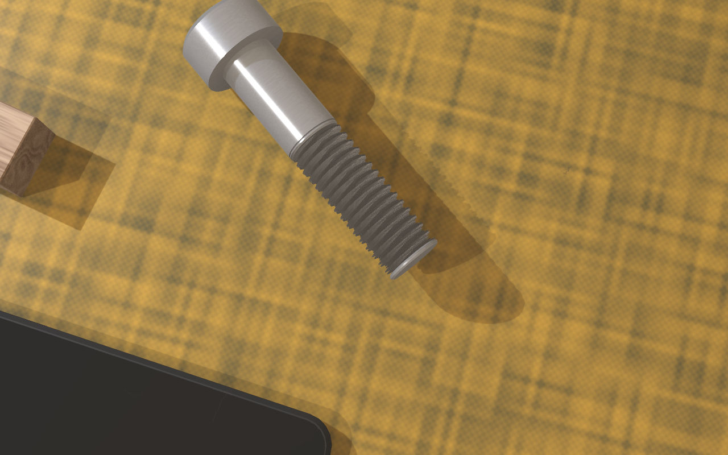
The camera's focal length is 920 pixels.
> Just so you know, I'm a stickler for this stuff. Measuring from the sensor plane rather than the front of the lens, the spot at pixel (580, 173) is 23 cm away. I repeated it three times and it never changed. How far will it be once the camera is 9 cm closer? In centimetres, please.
14 cm.
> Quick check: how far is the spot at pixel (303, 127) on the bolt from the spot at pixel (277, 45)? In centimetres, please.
2.9 cm.
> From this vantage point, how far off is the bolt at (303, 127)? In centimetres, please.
21.3 cm.
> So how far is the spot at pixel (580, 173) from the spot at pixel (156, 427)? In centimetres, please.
11.9 cm.
